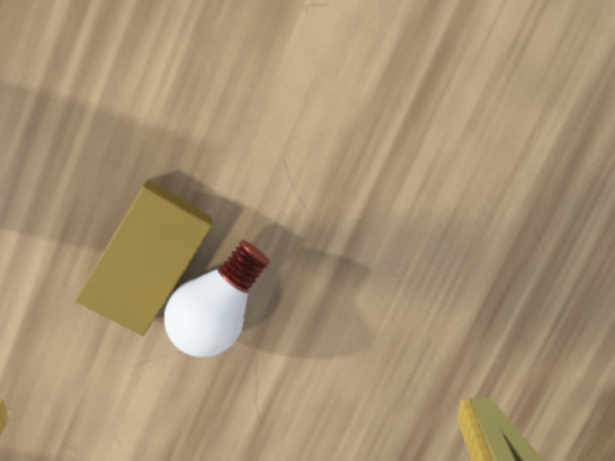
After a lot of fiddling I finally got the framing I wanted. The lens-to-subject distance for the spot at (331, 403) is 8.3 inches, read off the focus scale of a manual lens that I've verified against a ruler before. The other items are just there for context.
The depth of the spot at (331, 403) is 8.3 inches.
